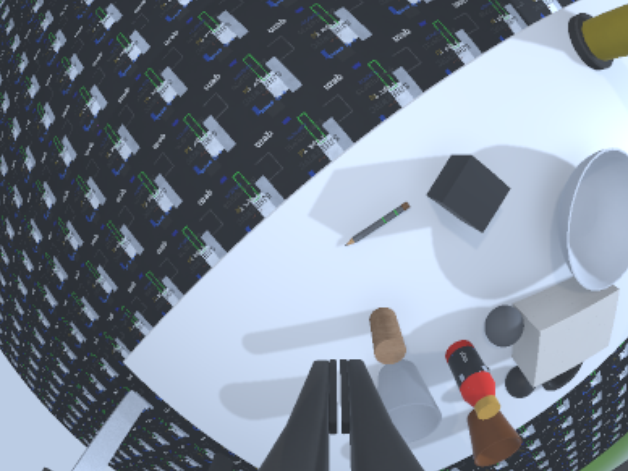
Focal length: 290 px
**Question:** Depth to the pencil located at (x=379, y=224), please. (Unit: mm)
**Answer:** 314 mm

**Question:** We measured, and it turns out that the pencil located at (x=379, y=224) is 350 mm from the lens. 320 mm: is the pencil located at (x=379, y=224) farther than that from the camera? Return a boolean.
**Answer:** True

